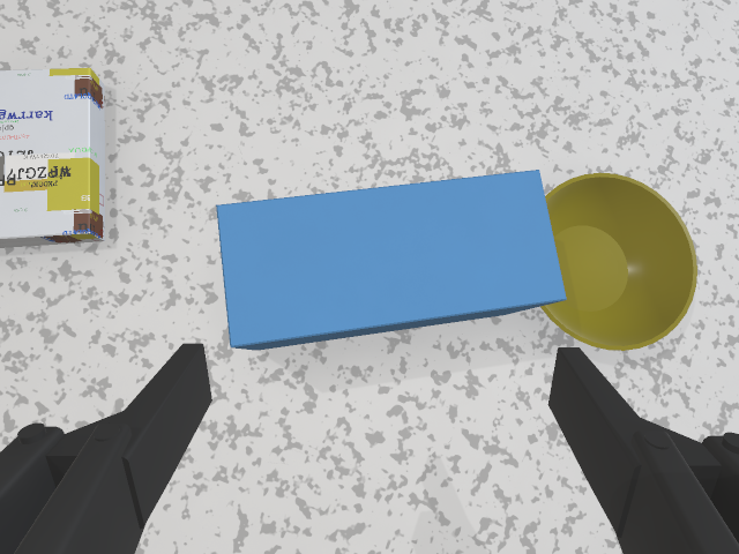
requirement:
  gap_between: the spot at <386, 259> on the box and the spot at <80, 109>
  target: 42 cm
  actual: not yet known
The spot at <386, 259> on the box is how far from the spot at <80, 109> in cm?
23.8
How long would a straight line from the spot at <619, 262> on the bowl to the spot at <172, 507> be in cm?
35.2
